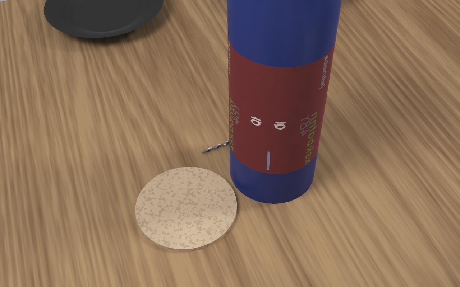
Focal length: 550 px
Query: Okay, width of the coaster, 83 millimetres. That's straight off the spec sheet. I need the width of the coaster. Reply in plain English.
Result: 83 millimetres
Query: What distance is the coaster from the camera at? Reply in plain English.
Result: It's 455 millimetres away.
